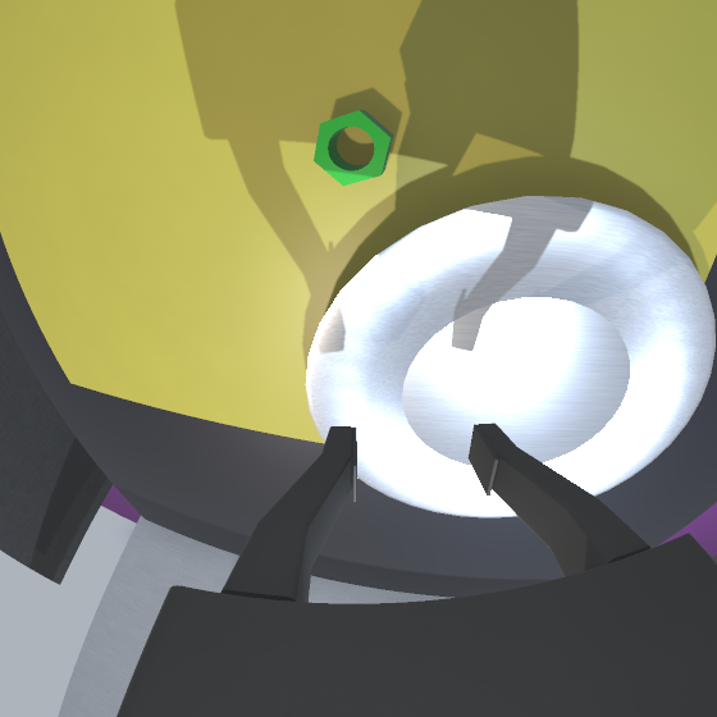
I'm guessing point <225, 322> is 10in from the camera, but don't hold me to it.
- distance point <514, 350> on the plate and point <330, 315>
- Approximately 3.6in.
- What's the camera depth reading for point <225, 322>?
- Approximately 7.6in.
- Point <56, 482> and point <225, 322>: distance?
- Approximately 23.3in.
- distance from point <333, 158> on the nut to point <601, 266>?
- Approximately 4.6in.
